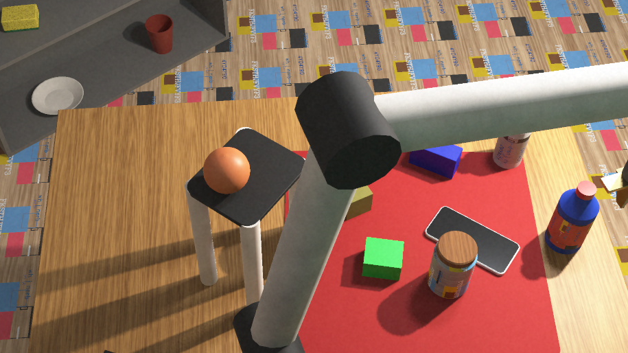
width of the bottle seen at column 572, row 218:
2.4 in
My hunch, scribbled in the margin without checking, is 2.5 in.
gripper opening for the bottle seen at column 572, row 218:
2.4 in
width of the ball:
2.5 in
